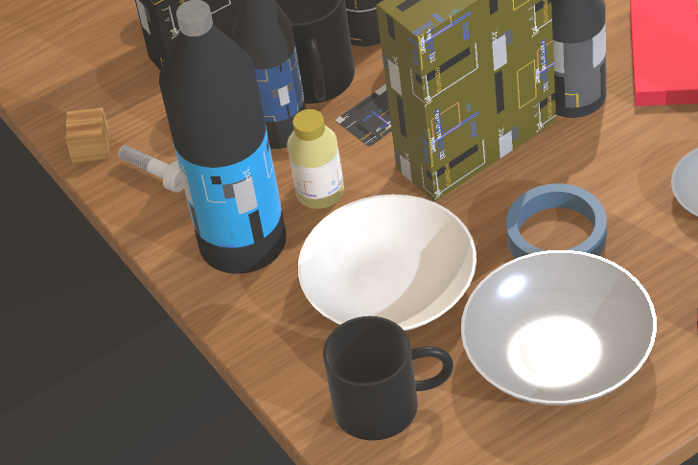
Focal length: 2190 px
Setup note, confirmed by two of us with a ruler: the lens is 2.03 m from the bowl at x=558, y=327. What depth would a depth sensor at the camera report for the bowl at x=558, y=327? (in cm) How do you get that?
Depth = 203.0 cm (your figure)
There's nothing to calculate: the depth is 203.0 cm.
